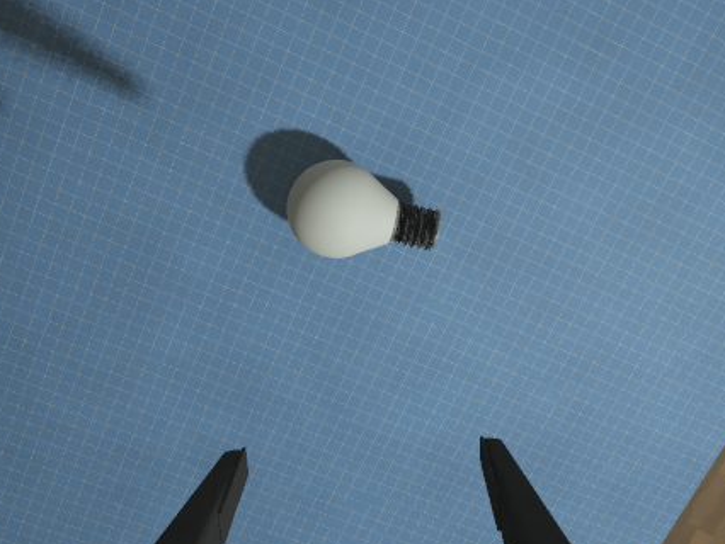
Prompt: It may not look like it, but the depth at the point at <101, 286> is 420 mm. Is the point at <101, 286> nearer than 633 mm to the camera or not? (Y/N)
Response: Y

